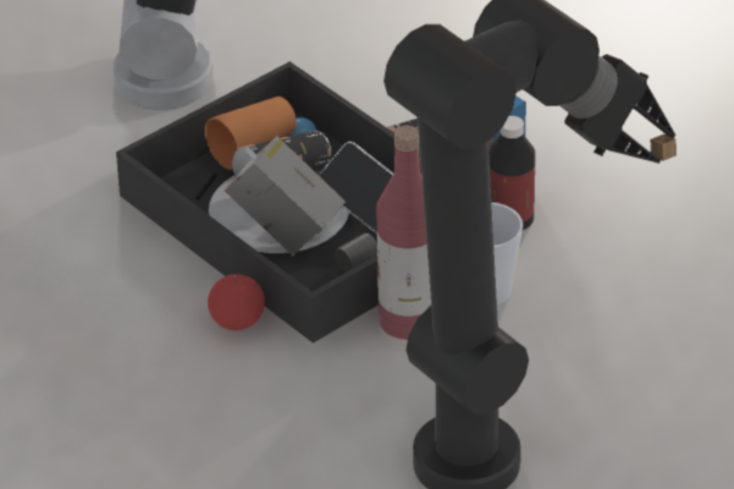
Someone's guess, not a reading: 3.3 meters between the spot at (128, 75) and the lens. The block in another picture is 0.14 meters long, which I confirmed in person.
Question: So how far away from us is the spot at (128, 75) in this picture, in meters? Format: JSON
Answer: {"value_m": 4.3}

